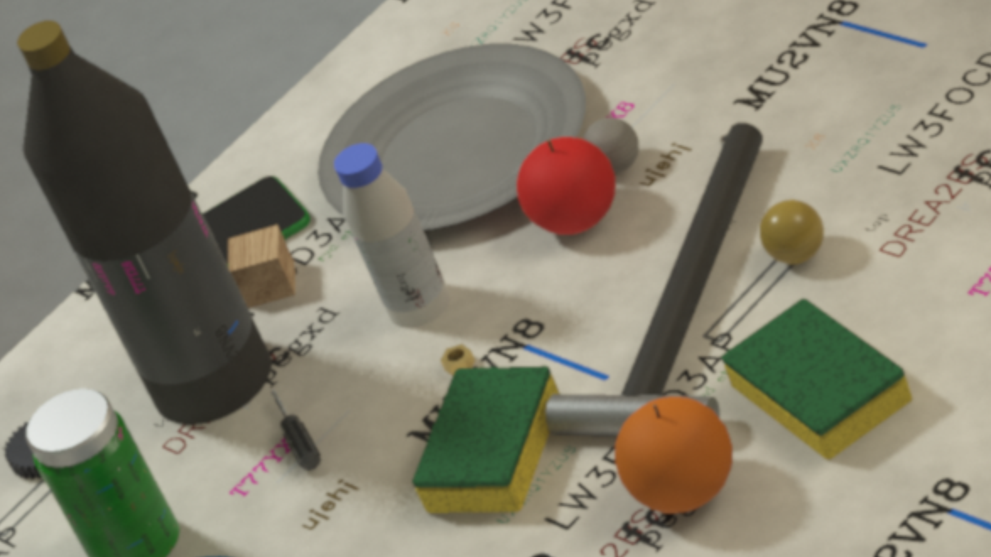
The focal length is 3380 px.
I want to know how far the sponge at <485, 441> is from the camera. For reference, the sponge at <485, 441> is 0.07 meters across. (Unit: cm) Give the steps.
Physical span ≈ 7.0 cm (given)
Opposite edges: (436, 421), (540, 458)
Span in the image = √((540 - 436)² + (458 - 421)²) = 110 px
Depth = focal length × physical span / span in the image = 3380 × 7.0 / 110 = 215.1 cm
